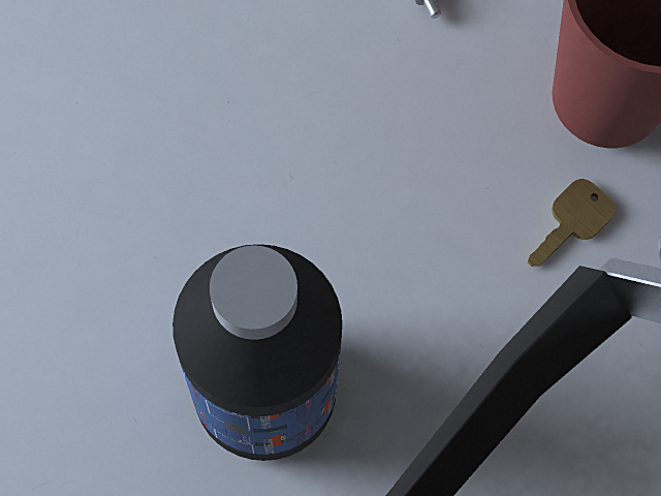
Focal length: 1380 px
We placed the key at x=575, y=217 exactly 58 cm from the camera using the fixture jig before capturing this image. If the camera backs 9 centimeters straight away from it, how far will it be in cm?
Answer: 67 centimeters
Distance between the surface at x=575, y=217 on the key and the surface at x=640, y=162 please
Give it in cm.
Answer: 4 centimeters
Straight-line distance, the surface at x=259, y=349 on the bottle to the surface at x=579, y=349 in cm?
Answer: 14.3 centimeters
